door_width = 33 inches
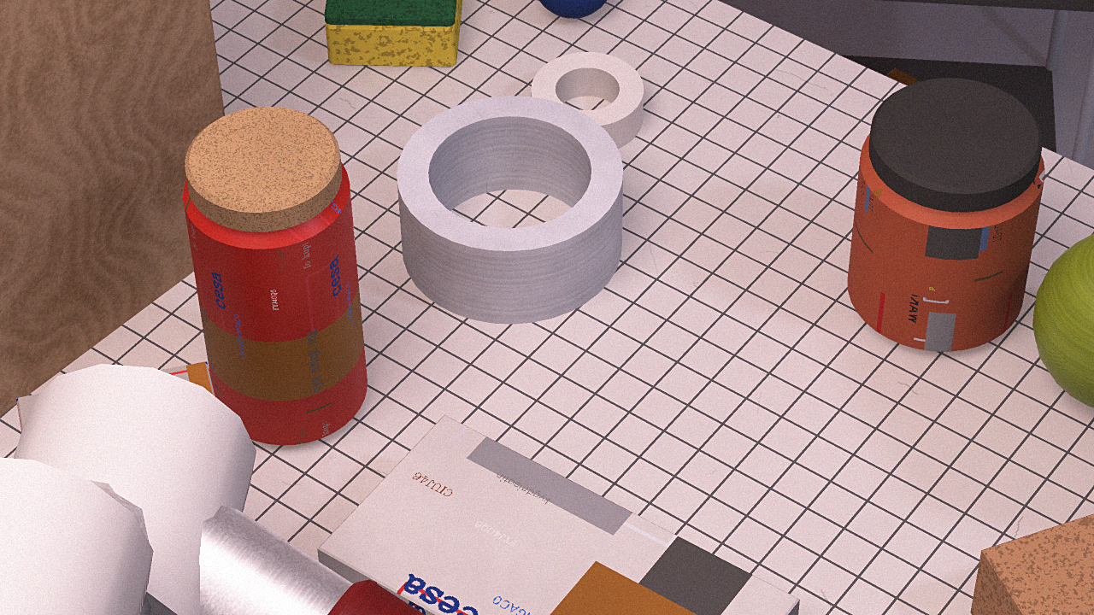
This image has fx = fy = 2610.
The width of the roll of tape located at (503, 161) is 4 inches.
